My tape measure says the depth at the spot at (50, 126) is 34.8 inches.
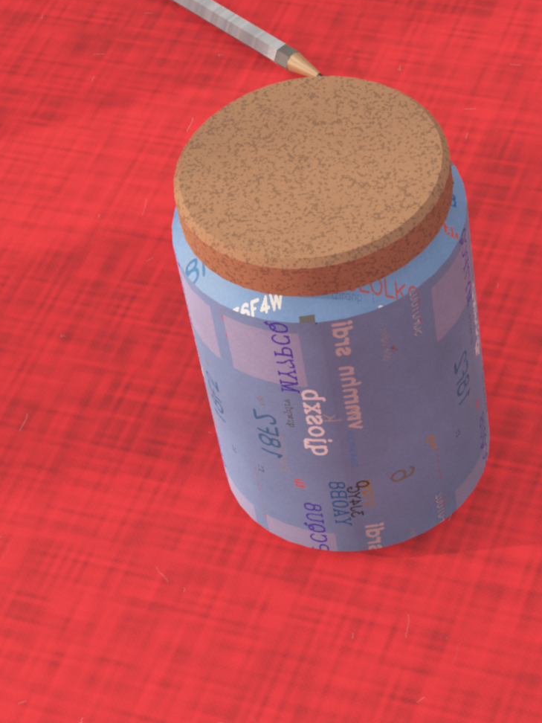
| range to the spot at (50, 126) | 34.8 inches. |
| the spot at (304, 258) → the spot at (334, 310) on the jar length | 0.8 inches. |
